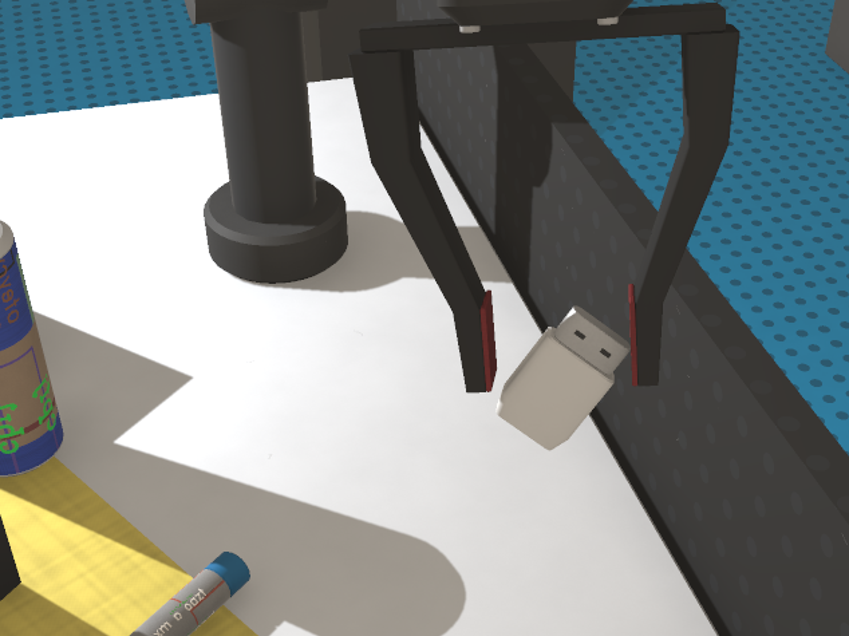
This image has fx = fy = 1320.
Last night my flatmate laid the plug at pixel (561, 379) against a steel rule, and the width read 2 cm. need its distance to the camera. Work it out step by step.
True span = 2.0 cm (your figure)
Edge pixels: (529, 353), (595, 404)
Span in the image = √((595 - 529)² + (404 - 353)²) = 83 px
Depth = focal length × true span / span in the image = 1320 × 2.0 / 83 = 31.8 cm
